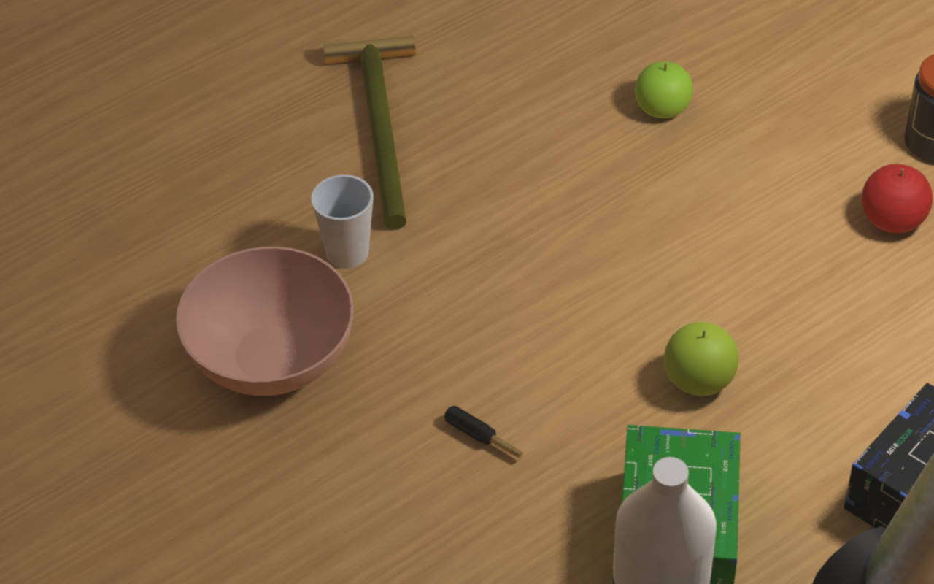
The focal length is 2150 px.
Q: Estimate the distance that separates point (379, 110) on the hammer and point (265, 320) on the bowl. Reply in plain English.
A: ~0.3 m
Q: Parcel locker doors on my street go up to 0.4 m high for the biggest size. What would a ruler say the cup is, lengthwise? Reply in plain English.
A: Probably 0.1 m.
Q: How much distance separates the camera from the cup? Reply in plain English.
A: Looks like 2.3 m.
